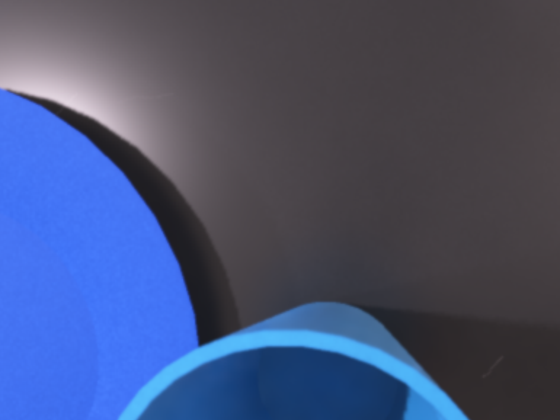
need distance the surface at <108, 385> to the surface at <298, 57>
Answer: 14 centimeters
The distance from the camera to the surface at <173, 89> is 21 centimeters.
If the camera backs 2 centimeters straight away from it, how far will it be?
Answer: 23 centimeters
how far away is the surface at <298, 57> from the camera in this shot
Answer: 20 centimeters
